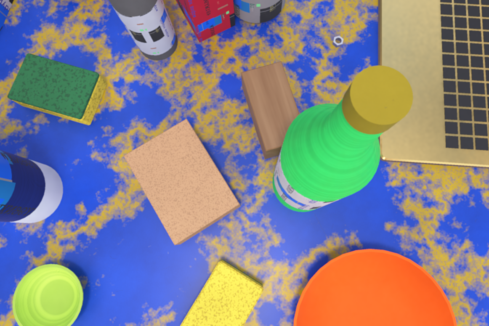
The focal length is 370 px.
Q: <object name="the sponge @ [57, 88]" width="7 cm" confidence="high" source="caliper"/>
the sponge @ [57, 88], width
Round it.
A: 7 cm, going by the figure you gave.
